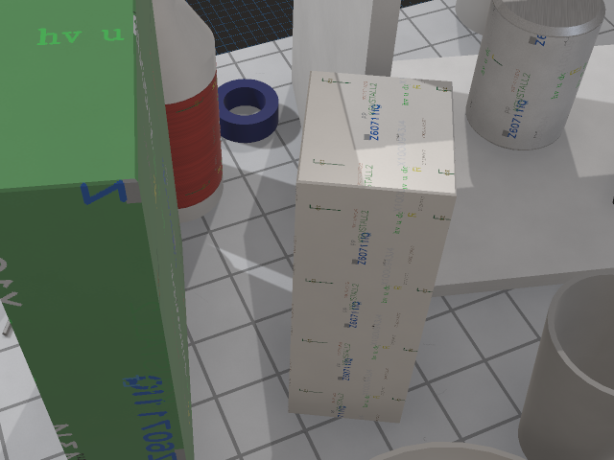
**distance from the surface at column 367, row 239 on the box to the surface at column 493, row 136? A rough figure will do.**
0.28m.

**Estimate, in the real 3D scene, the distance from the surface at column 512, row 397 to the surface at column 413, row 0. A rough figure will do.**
1.89m.

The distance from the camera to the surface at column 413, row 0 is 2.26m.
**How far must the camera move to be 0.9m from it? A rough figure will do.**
1.36m.

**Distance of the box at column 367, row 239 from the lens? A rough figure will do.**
0.37m.

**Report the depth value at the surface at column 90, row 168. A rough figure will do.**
0.25m.

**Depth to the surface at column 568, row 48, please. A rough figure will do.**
0.56m.

